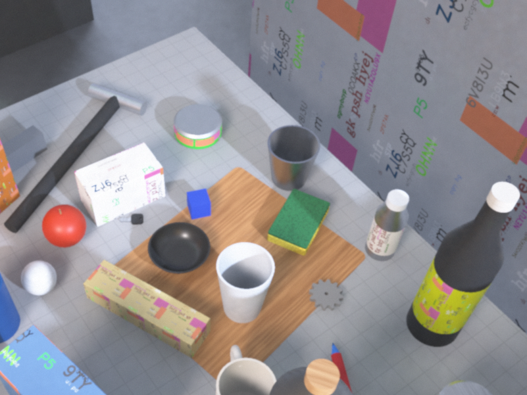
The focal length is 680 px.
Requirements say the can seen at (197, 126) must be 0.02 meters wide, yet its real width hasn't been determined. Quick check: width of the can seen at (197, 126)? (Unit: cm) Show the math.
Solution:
Depth ~ 117.9 cm
Edge pixels: (174, 126), (221, 126)
Apparent size = 221 - 174 = 47 px
Physical size = depth * apparent size / focal length = 117.9 * 47 / 680 = 8.1 cm
